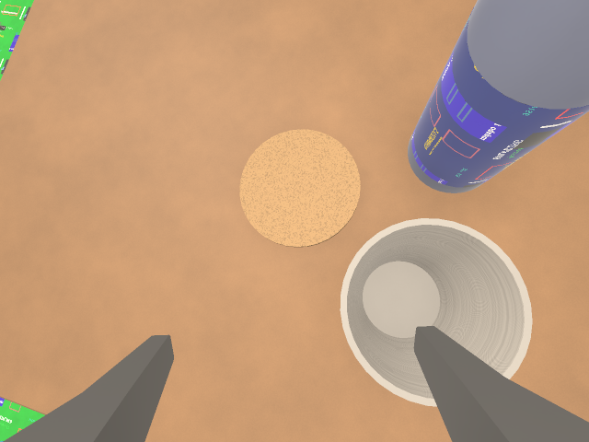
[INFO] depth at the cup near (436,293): 22 centimetres
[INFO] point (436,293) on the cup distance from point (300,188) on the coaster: 12 centimetres
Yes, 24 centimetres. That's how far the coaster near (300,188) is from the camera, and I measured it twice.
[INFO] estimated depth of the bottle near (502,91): 12 centimetres
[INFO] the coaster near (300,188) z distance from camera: 24 centimetres
